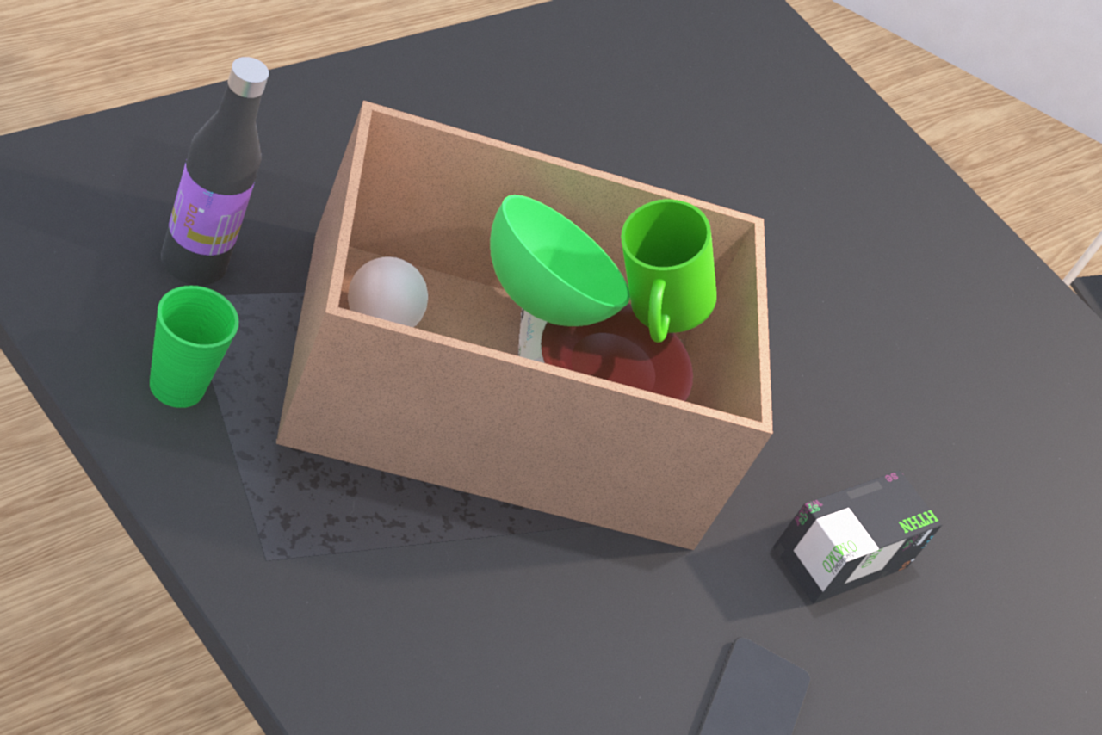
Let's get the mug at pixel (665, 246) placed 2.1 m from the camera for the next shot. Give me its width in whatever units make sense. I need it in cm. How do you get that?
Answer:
Distance ≈ 162.5 cm
Edge pixels: (626, 275), (713, 262)
Size in pixels = √((713 - 626)² + (275 - 262)²) = 88 px
Focal length ≈ 1910 px
Actual size = distance · size in pixels / focal length = 162.5 · 88 / 1910 = 7.5 cm
